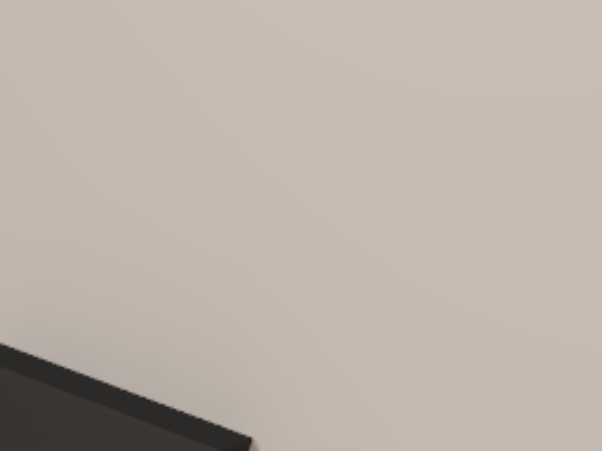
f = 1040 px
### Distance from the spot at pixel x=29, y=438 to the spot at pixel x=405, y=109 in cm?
10.4

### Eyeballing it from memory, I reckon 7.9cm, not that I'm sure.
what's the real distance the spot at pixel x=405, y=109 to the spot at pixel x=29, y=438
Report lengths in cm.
10.4

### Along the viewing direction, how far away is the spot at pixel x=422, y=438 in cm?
21.9

